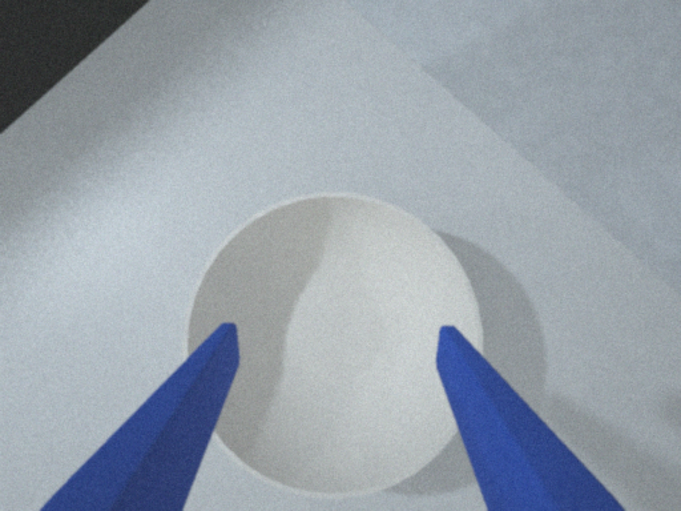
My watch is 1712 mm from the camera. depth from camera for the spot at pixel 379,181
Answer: around 279 mm
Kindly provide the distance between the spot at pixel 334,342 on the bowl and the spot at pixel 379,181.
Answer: around 129 mm
